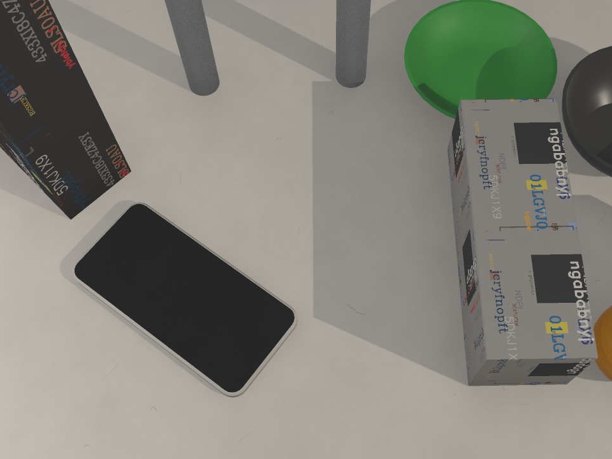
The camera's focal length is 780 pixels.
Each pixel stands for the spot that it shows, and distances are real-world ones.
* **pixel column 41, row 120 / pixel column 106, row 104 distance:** 148 mm
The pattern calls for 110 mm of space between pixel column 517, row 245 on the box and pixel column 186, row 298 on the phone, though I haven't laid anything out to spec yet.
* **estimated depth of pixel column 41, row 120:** 499 mm
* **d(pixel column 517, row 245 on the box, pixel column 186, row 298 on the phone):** 235 mm
